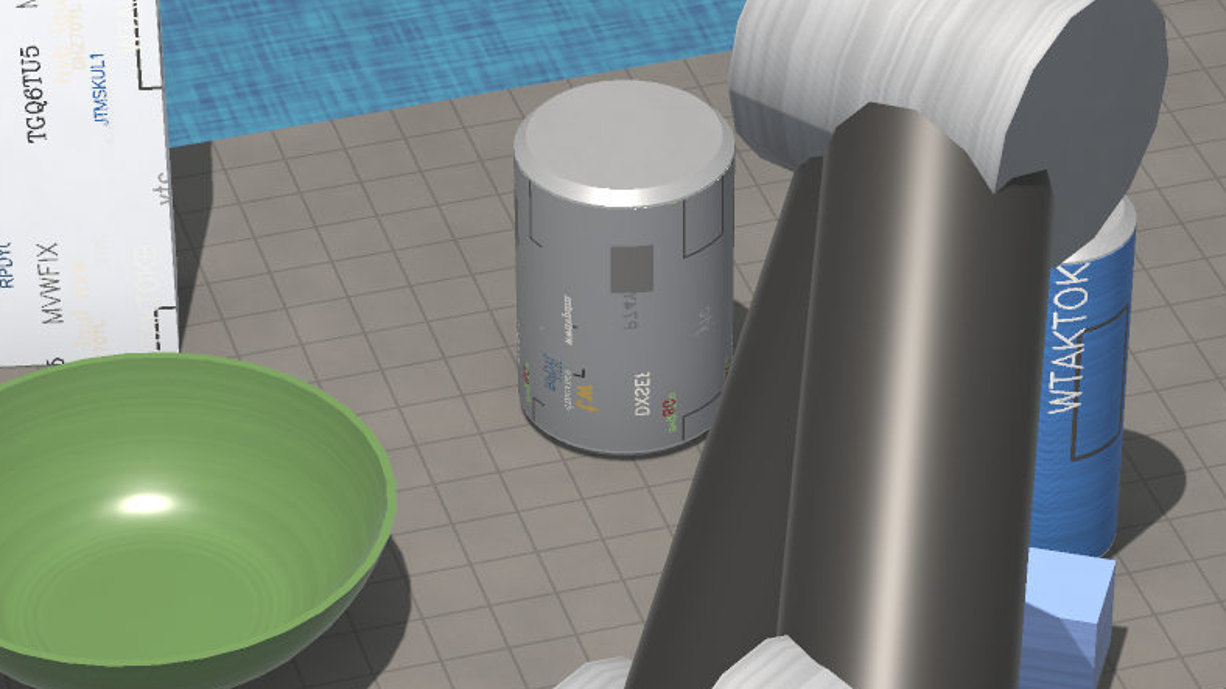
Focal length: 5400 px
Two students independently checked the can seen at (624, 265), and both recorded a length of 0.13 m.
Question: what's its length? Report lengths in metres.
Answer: 0.13

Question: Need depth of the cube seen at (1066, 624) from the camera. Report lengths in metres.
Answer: 1.75

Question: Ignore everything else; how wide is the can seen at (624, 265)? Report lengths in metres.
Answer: 0.07

